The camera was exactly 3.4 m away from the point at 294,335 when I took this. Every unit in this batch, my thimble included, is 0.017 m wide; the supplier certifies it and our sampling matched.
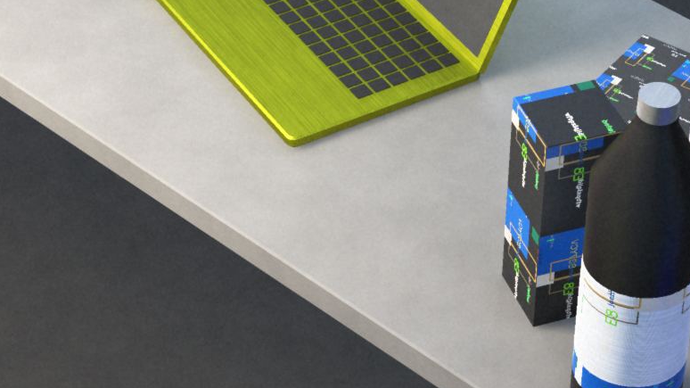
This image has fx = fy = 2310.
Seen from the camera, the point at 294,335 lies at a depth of 3.4 m.
